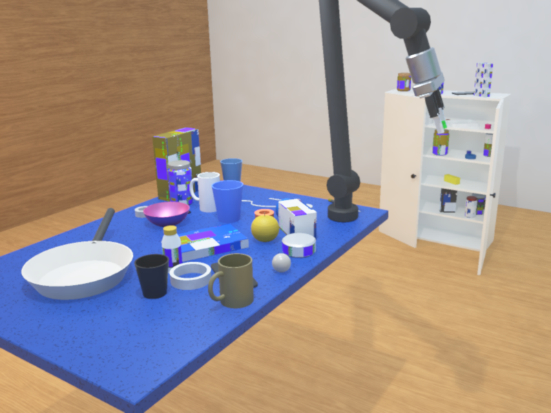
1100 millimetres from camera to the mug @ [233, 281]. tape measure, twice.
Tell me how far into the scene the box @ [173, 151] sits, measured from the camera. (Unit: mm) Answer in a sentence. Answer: The depth is 1748 millimetres.
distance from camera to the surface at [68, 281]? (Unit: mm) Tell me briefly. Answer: 1245 millimetres from the camera.
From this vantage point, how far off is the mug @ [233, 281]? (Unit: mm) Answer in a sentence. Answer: The stated value is 1100 millimetres.
